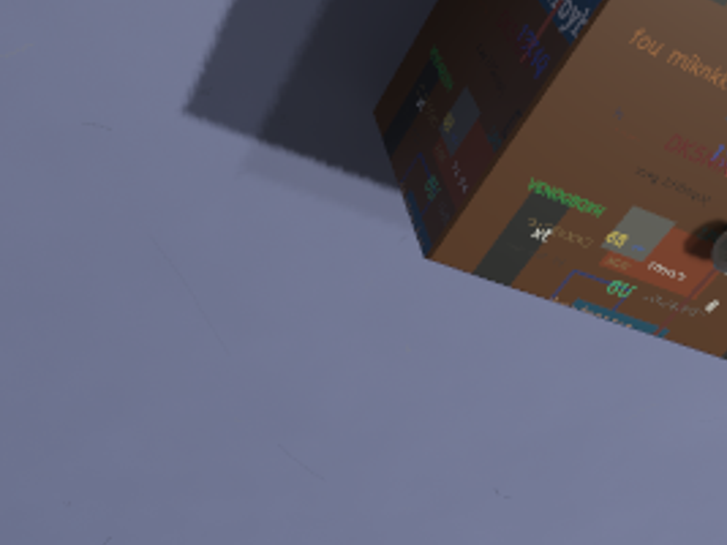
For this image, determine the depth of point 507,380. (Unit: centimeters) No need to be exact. Approx. 31cm.
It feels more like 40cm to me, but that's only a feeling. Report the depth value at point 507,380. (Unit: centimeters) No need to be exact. Approx. 31cm.
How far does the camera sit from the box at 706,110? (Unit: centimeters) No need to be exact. Approx. 18cm.
